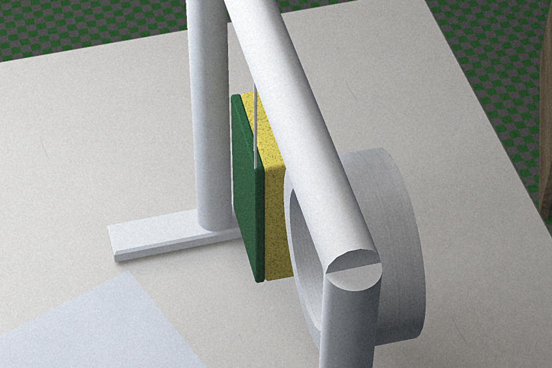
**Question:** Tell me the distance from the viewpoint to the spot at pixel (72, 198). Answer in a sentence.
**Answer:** The spot at pixel (72, 198) has a depth from the camera of 1.082 m.

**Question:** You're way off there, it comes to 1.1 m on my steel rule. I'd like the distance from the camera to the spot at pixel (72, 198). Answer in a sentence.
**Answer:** The camera sees the spot at pixel (72, 198) at a depth of 1.1 m.

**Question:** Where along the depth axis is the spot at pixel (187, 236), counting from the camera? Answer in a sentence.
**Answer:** Measured from the camera, the spot at pixel (187, 236) is 1.058 m away.

